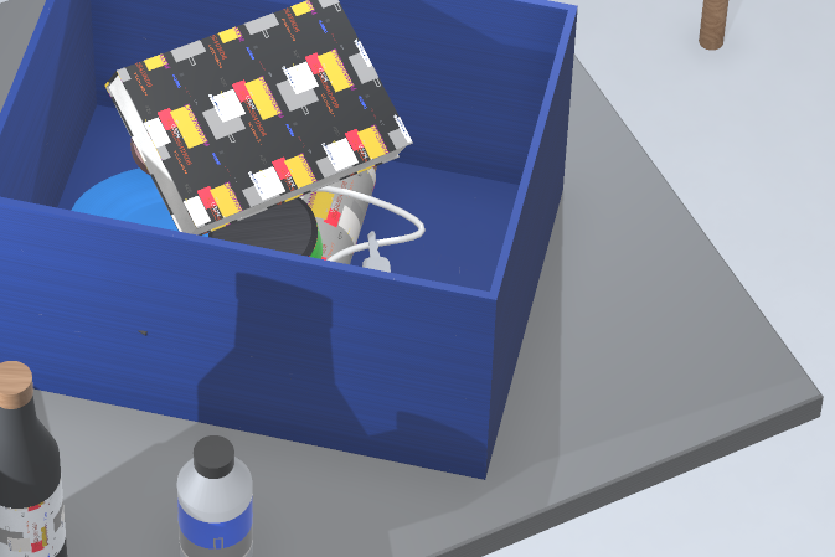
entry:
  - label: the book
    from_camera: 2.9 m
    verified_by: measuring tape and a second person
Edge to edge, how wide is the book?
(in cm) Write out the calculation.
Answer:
Depth = 290.0 cm (from the question)
Edges: (226, 31), (293, 199)
Apparent size = sqrt((293 - 226)^2 + (199 - 31)^2) = 181 px
Focal length: about 3800 px
Physical size = depth * apparent size / focal length = 290.0 * 181 / 3800 = 13.8 cm
